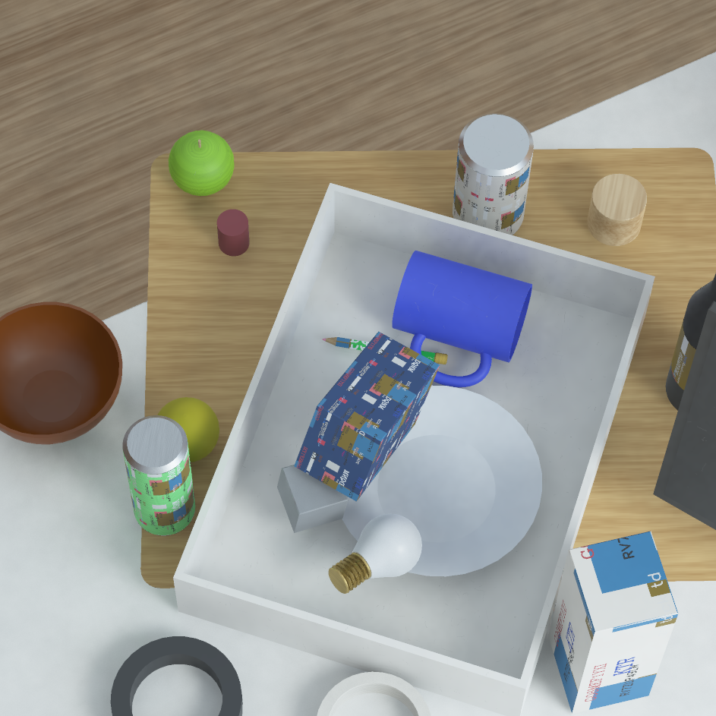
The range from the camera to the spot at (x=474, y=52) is 3.04 m.
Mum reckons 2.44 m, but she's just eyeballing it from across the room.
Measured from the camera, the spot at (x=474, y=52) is 3.04 m away.
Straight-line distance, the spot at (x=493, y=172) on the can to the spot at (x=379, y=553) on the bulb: 0.36 m.
